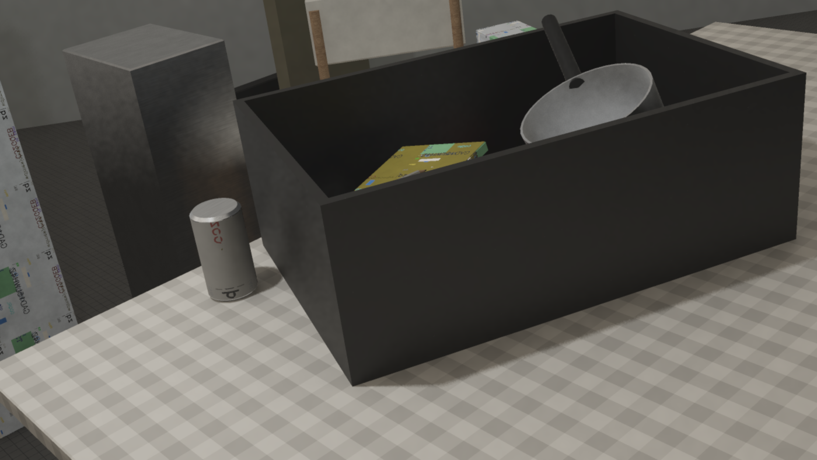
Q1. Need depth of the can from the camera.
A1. Approximately 124 centimetres

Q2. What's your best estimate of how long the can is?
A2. Approximately 13 centimetres

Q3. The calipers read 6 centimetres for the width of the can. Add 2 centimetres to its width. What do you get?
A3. 8 centimetres

